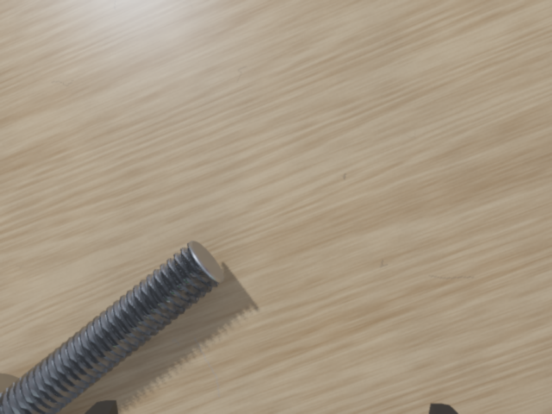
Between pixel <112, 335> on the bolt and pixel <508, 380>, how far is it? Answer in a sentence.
My estimate is 0.15 m.
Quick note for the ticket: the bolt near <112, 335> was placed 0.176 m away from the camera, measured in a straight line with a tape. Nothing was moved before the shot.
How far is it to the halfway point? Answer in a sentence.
That comes to 0.088 m.
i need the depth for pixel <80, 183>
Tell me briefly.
Depth: 0.206 m.
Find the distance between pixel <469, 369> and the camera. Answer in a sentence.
The camera is 0.189 m from pixel <469, 369>.
